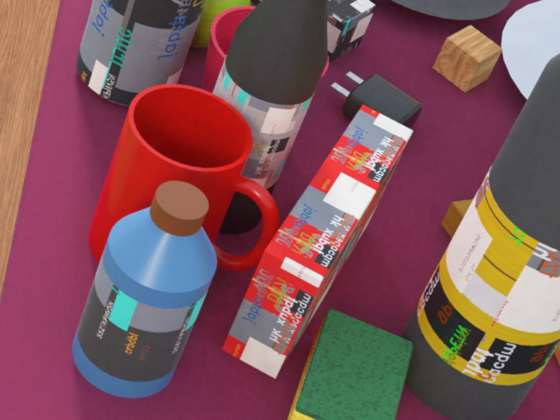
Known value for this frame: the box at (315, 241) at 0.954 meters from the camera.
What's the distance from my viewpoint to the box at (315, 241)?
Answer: 0.954 meters
